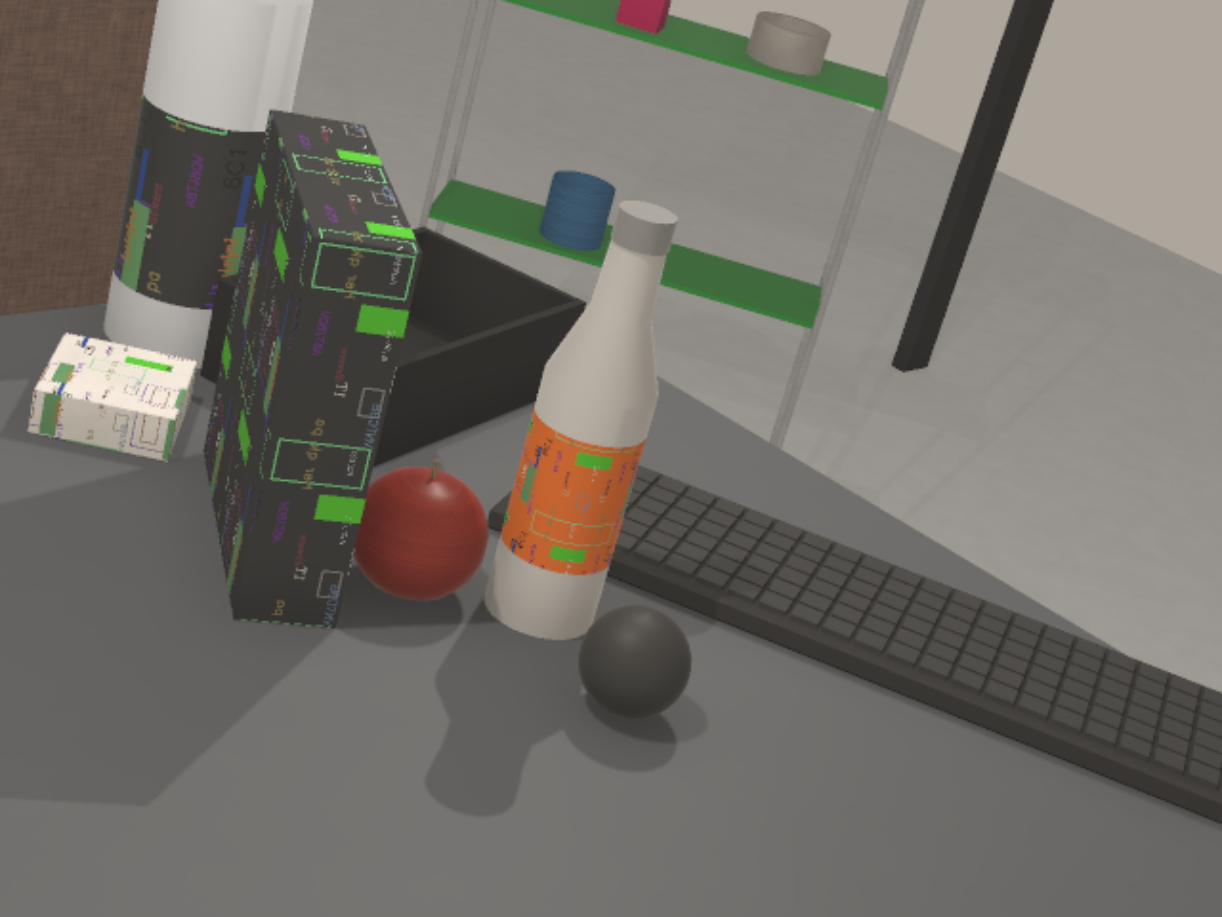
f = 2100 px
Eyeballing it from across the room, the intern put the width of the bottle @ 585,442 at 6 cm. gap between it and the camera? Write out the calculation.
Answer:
Real size ~ 5.9 cm
Endpoints: (534, 403), (646, 435)
Size in the image = sqrt((646 - 534)**2 + (435 - 403)**2) = 116 px
Depth = focal length * real size / size in the image = 2100 * 5.9 / 116 = 106.8 cm
